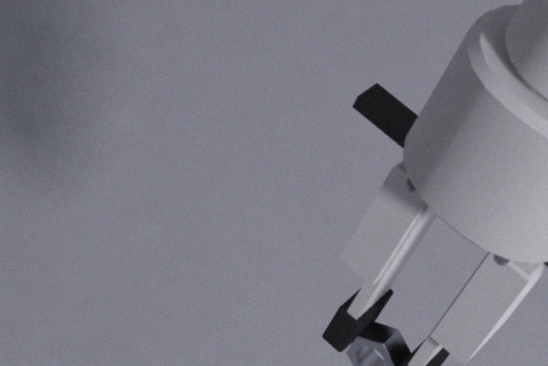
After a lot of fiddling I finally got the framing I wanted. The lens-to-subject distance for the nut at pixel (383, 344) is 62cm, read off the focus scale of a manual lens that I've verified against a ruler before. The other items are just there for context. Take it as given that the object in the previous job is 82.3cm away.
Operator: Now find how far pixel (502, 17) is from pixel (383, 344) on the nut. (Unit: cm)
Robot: 18.7
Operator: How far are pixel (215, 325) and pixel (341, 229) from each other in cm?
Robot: 13.8
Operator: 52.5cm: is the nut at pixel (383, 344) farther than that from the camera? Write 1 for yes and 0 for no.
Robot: 1
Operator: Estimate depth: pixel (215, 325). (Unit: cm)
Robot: 110.4
